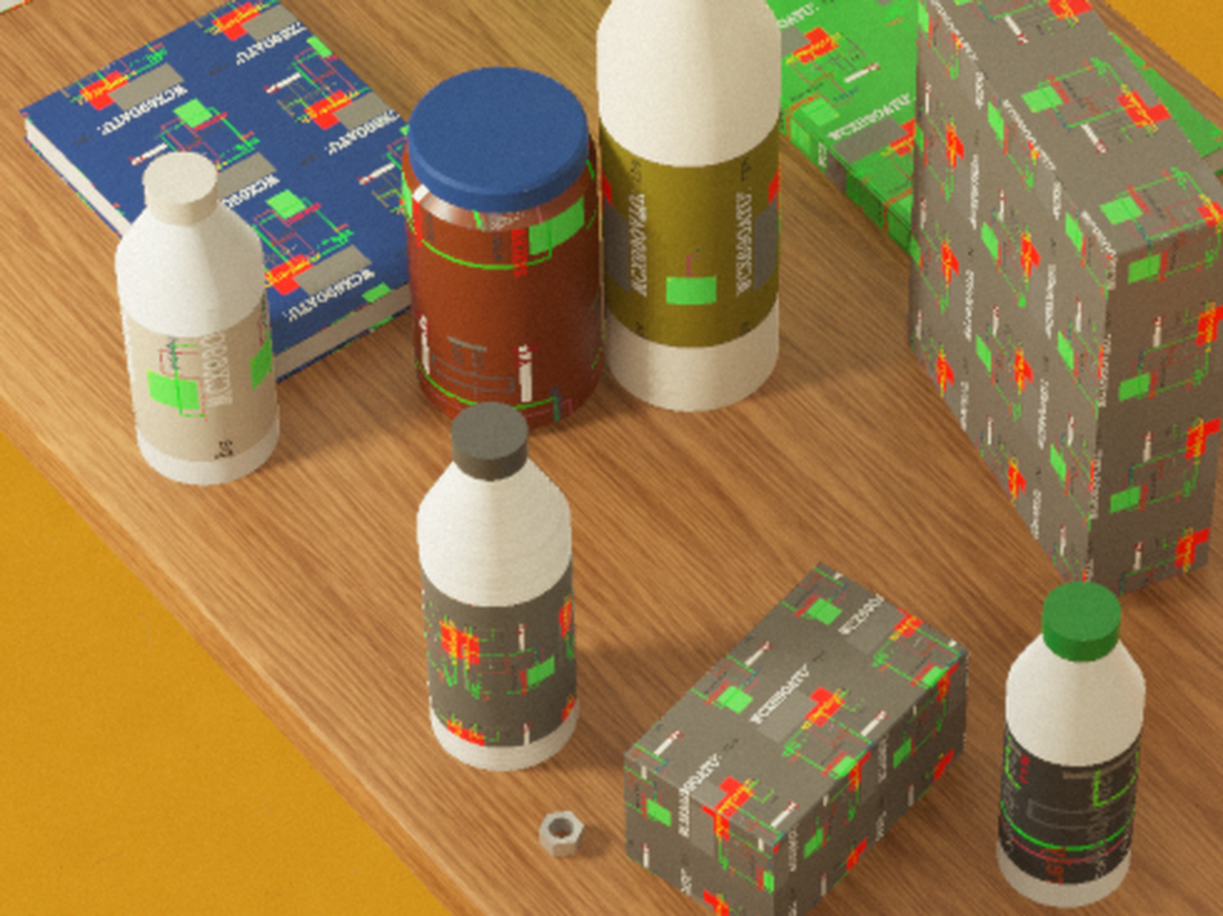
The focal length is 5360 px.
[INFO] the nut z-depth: 2.17 meters.
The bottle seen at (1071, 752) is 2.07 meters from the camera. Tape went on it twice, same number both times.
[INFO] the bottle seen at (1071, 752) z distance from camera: 2.07 meters.
